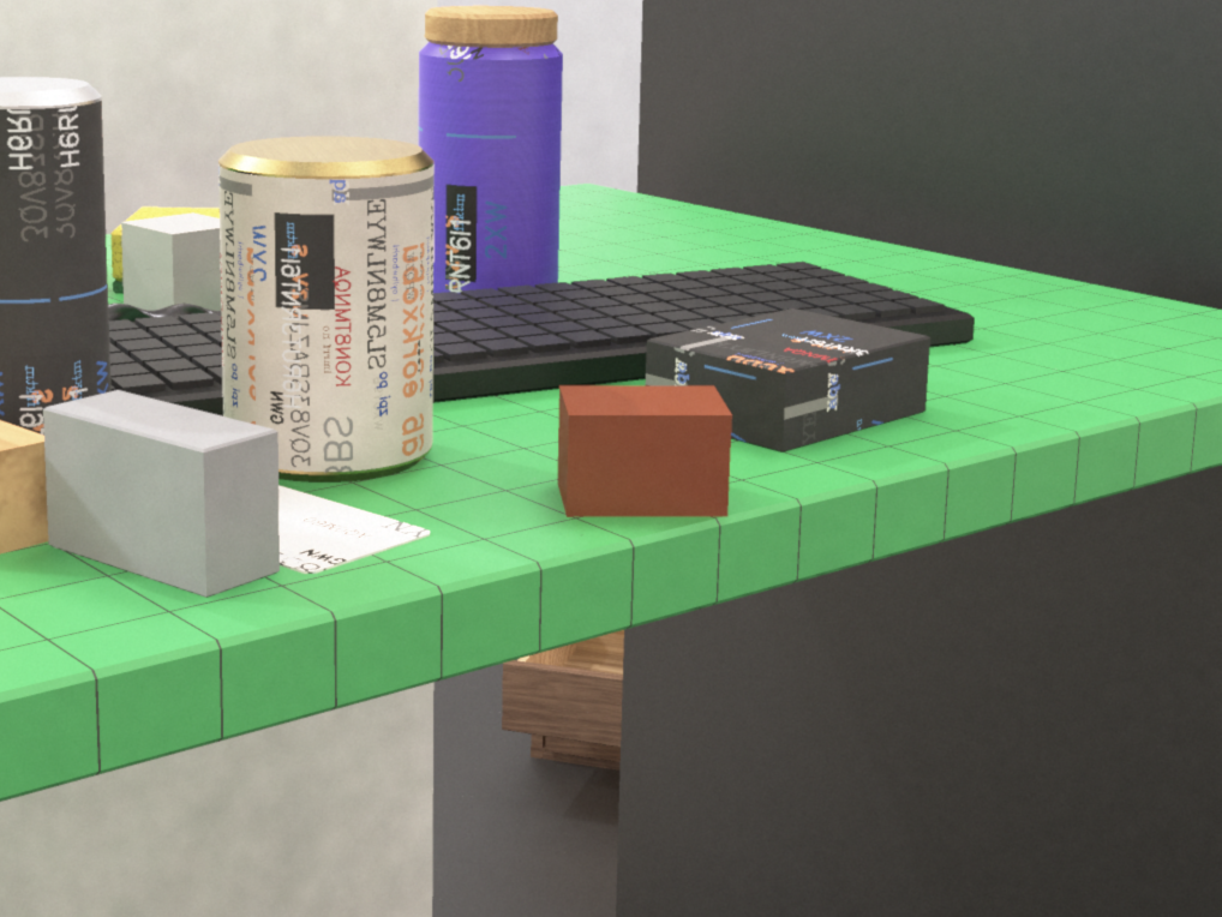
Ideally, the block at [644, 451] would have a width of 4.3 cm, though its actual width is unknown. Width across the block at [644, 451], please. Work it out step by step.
Distance from the camera ≈ 67.8 cm
Edges: (558, 451), (730, 451)
Size in the image = 730 − 558 = 172 px
Focal length ≈ 2090 px
Actual size = distance from the camera × size in the image ÷ focal length = 67.8 × 172 ÷ 2090 = 5.6 cm
